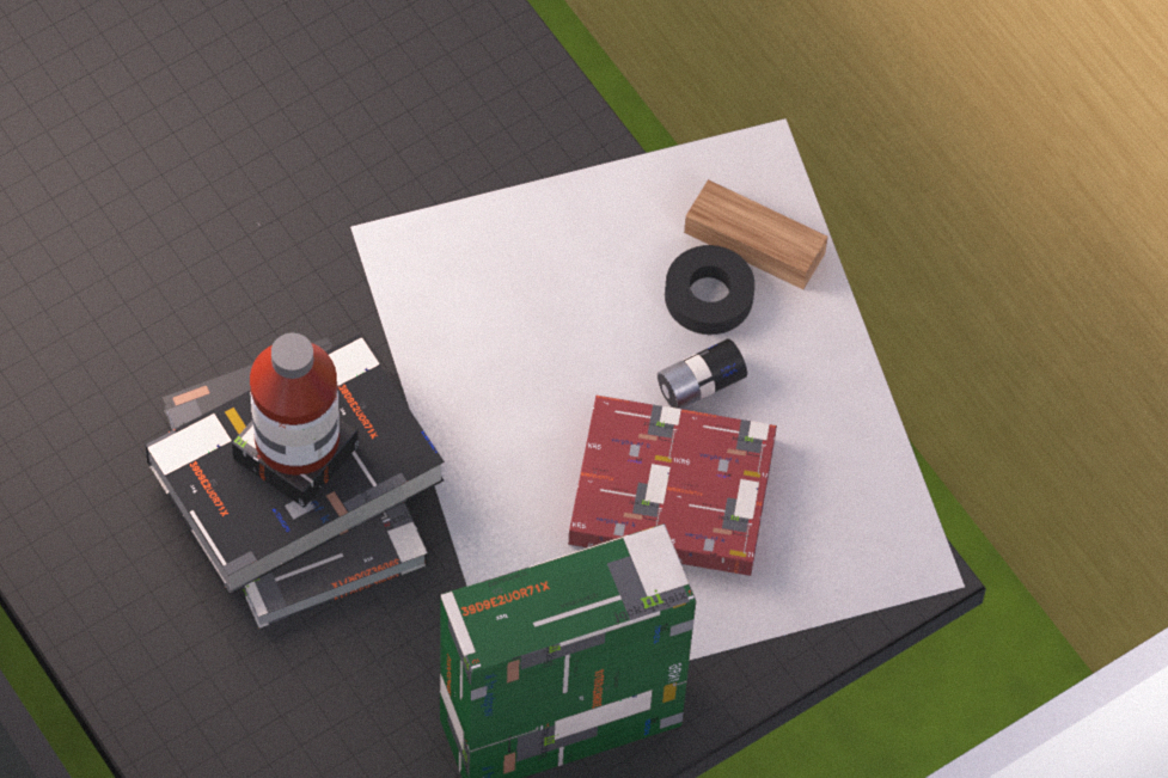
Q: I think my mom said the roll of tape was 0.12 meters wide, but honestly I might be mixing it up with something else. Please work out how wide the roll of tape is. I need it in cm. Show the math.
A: Distance ≈ 348.6 cm
Edges: (665, 289), (753, 289)
Apparent size = 753 − 665 = 88 px
Focal length ≈ 4550 px
Actual size = distance × apparent size / focal length = 348.6 × 88 / 4550 = 6.7 cm
